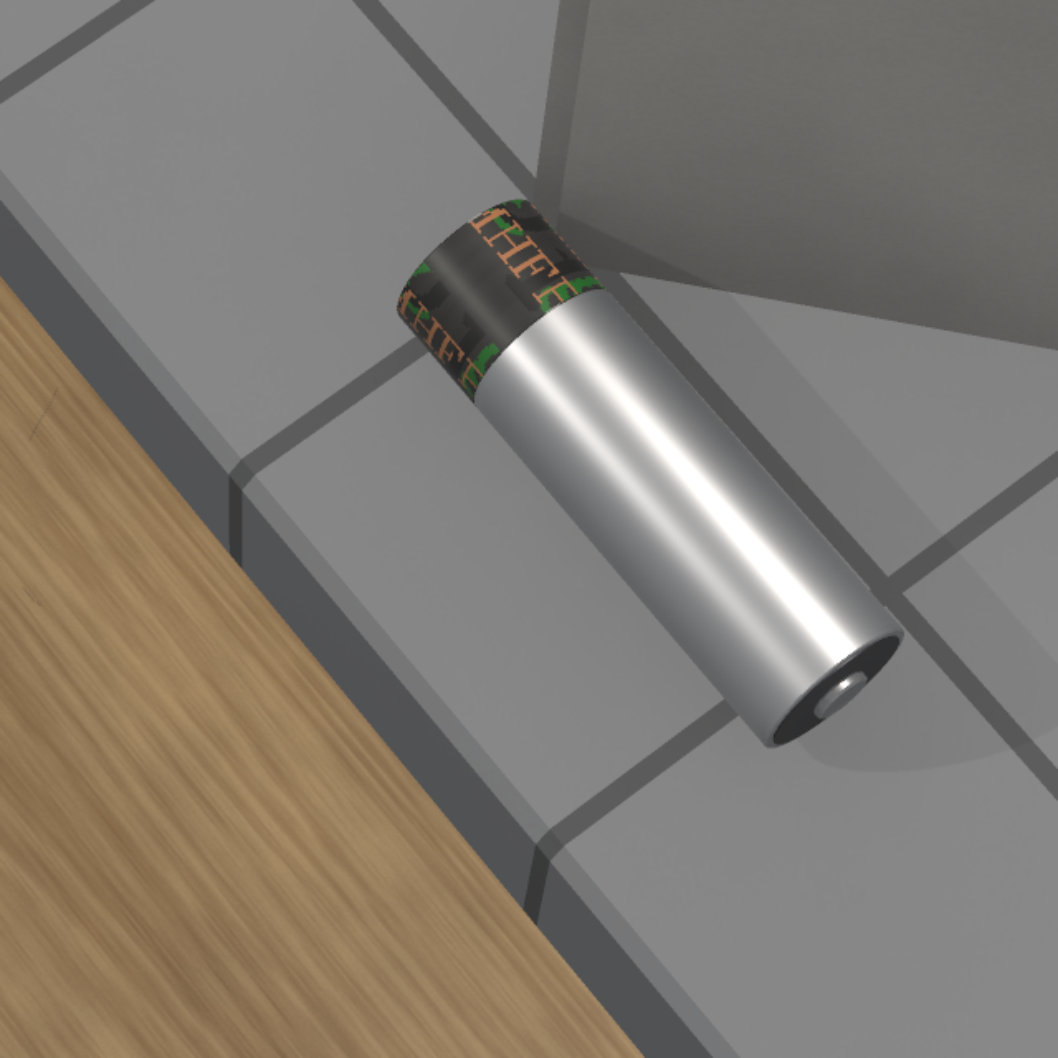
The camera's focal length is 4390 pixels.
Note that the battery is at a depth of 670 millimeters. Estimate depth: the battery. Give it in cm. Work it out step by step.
Depth ≈ 67.0 cm (given)
Answer: 67.0 cm
